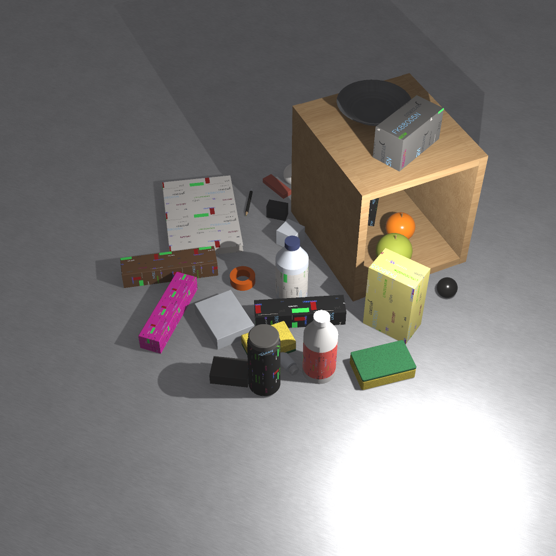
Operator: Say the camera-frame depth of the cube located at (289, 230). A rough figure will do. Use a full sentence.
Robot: The camera is separated from the cube located at (289, 230) by 2 meters.
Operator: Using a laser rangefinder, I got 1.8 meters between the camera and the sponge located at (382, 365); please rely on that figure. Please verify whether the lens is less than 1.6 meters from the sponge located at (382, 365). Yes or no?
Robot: No
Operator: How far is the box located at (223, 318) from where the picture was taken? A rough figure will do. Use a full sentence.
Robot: Measured from the camera, the box located at (223, 318) is 1.9 meters away.
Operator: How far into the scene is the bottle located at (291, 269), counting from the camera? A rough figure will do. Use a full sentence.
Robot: The bottle located at (291, 269) is at a depth of 1.9 meters.
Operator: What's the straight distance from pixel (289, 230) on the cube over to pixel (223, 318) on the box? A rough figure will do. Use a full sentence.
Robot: Taking depth into account, pixel (289, 230) on the cube and pixel (223, 318) on the box are 0.3 meters apart.
